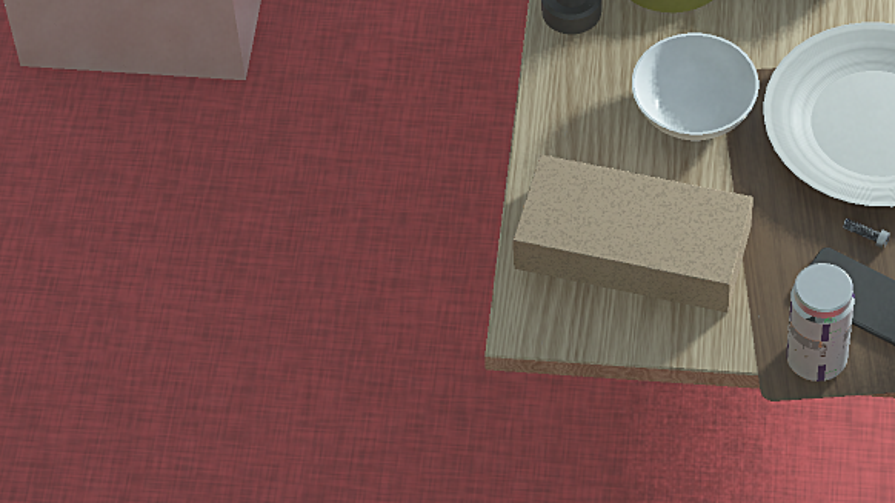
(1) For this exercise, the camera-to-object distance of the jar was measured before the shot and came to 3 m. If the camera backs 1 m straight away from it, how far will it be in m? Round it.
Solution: 4 m
